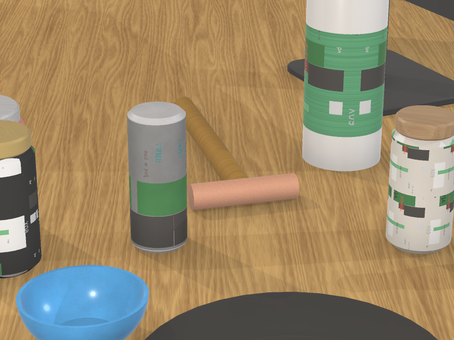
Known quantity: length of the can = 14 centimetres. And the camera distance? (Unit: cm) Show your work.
Real size ≈ 14.0 cm (as stated)
Opposite edges: (156, 101), (158, 253)
Size in the image = √((158 − 156)² + (253 − 101)²) = 152 px
Focal length ≈ 1220 px
Depth = focal length × real size / size in the image = 1220 × 14.0 / 152 = 112.4 cm
